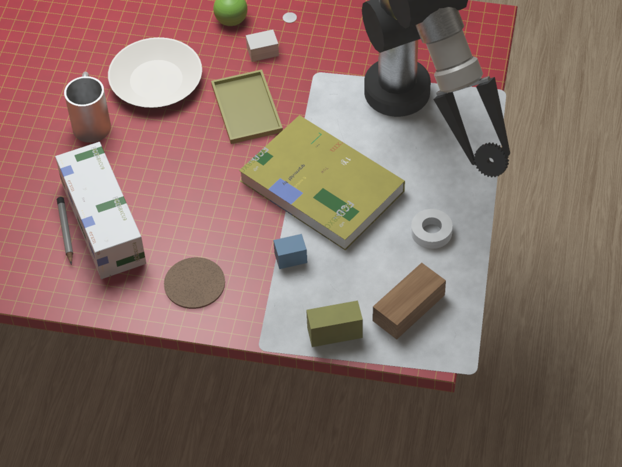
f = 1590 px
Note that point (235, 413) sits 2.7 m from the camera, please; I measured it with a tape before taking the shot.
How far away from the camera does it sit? 2.7 m
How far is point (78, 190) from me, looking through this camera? Approx. 2.12 m
